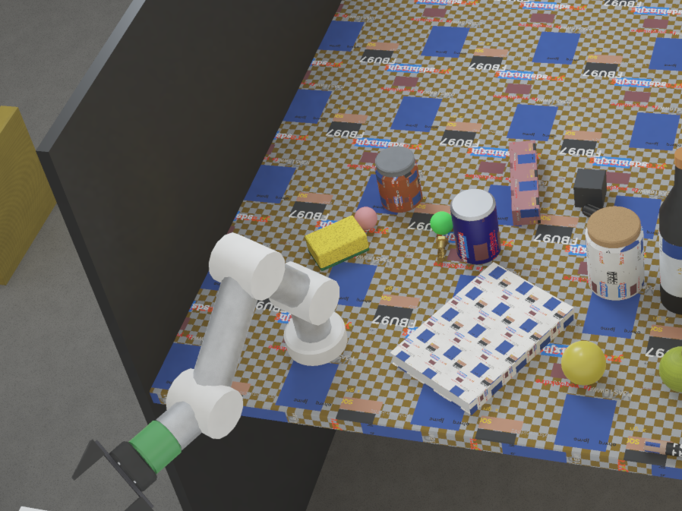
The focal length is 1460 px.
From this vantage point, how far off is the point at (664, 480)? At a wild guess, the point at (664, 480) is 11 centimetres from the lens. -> The range from the camera to the point at (664, 480) is 303 centimetres.
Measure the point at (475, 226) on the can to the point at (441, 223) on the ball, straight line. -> The straight-line distance between the point at (475, 226) on the can and the point at (441, 223) on the ball is 11 centimetres.
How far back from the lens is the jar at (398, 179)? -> Seen from the camera, the jar at (398, 179) lies at a depth of 248 centimetres.
